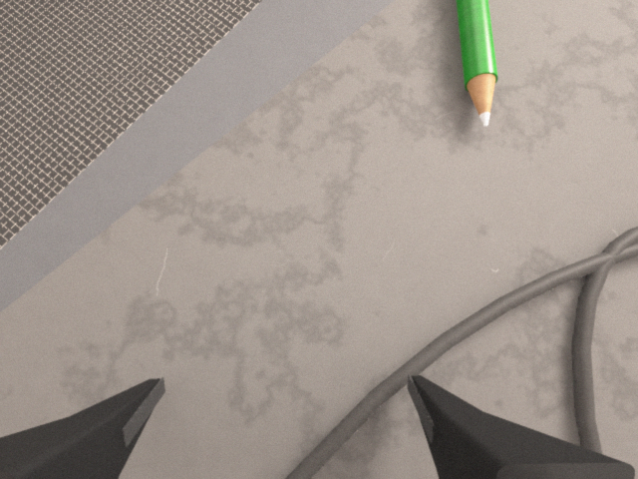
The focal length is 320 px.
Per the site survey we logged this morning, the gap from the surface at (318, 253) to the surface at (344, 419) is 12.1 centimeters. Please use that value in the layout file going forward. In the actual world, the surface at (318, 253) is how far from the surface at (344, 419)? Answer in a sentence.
A straight line from the surface at (318, 253) to the surface at (344, 419) would be 12.1 centimeters long.
